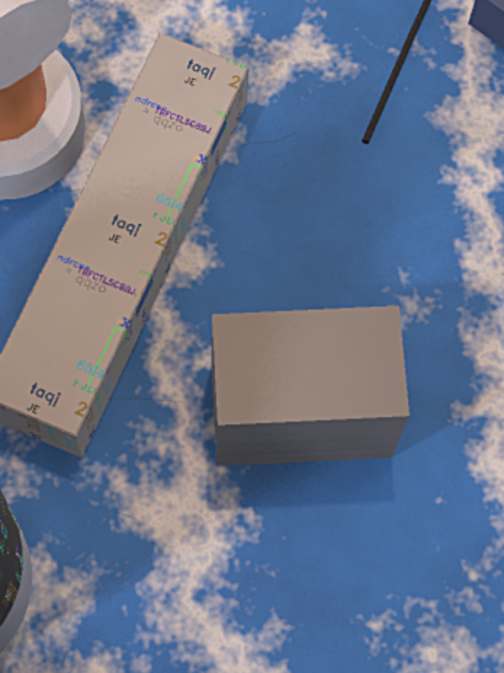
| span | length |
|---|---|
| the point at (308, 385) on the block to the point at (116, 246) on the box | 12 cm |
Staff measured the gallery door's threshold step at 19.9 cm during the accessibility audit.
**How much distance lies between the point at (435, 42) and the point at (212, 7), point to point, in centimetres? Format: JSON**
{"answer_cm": 11.7}

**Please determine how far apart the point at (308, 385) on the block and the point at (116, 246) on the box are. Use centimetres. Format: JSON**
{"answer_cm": 12}

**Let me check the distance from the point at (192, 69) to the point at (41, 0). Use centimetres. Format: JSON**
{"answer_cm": 14}

